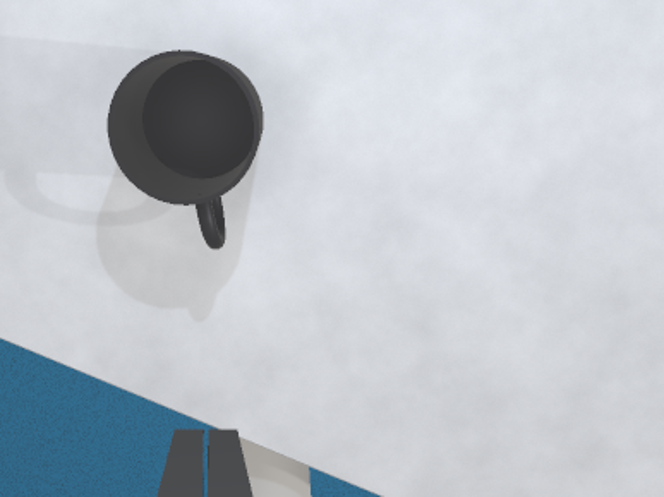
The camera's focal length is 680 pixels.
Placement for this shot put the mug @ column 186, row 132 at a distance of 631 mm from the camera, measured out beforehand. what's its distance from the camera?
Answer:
Measured from the camera, the mug @ column 186, row 132 is 631 mm away.
